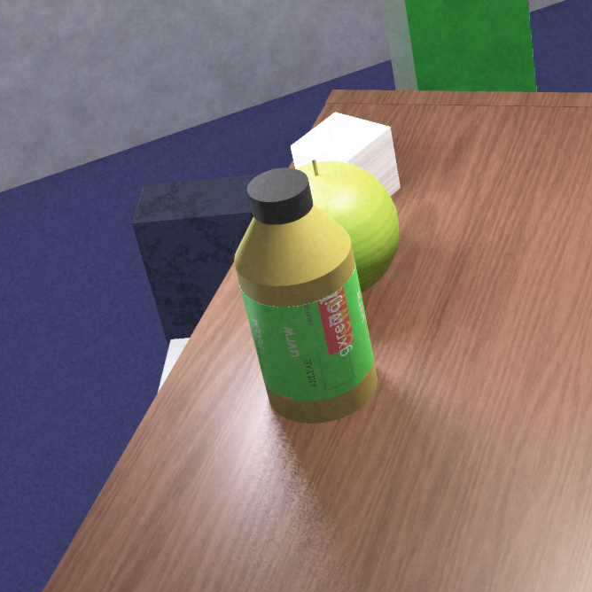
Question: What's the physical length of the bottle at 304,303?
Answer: Approximately 5.2 inches

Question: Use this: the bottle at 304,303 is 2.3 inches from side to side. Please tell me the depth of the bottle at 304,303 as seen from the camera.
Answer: Approximately 30.6 inches

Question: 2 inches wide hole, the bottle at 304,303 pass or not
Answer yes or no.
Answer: No

